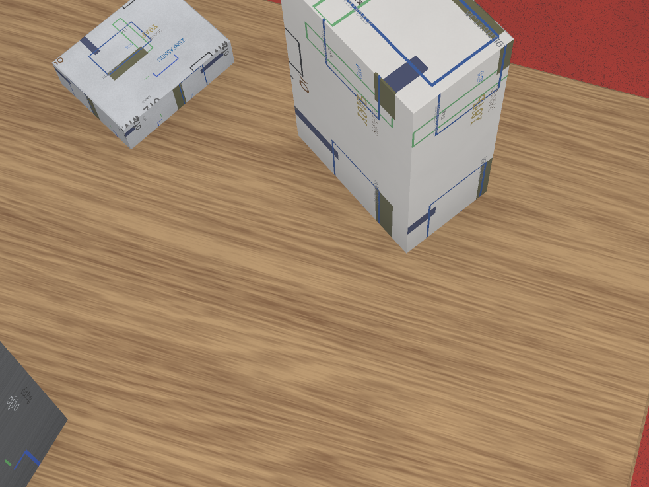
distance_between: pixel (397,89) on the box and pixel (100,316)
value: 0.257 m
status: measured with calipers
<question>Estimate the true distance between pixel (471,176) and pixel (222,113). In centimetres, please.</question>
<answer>17.6</answer>
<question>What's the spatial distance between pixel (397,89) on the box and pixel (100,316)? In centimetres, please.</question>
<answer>25.7</answer>
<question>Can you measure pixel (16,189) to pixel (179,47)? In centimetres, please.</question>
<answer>13.8</answer>
